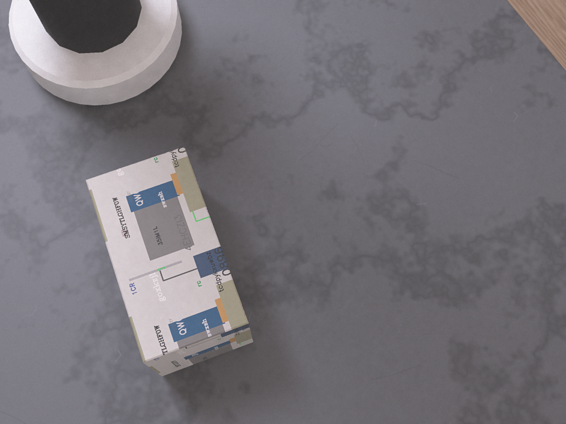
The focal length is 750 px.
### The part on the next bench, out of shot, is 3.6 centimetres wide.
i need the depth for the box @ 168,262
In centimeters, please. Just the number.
45.8

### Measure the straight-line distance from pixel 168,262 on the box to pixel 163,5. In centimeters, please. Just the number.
21.4

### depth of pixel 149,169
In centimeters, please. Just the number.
47.8

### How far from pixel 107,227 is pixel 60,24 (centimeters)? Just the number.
15.4

